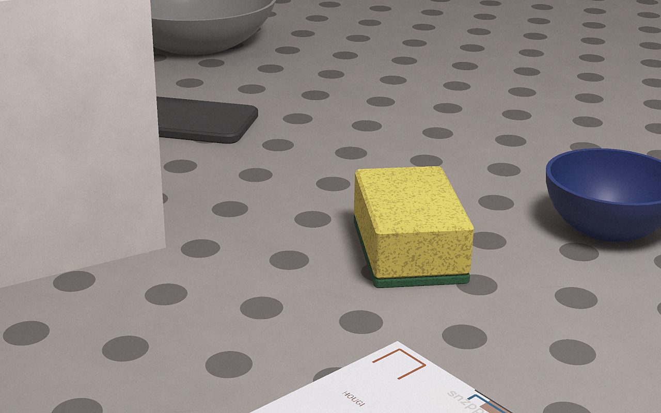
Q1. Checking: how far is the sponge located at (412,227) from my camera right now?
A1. 61.5 centimeters

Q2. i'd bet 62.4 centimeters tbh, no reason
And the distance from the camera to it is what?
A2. 61.5 centimeters

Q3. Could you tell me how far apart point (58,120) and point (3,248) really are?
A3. 8.3 centimeters

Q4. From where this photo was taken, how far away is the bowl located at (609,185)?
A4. 72.6 centimeters

